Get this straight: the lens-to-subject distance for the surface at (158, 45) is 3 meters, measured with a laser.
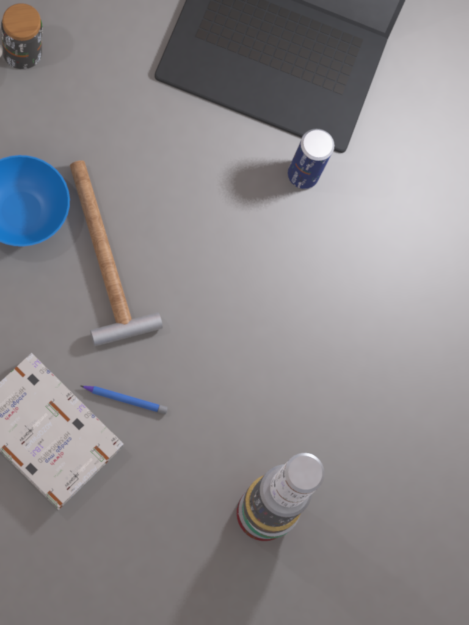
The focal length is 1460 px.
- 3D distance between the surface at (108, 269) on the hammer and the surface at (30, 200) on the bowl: 0.21 meters
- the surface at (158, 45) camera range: 3 meters
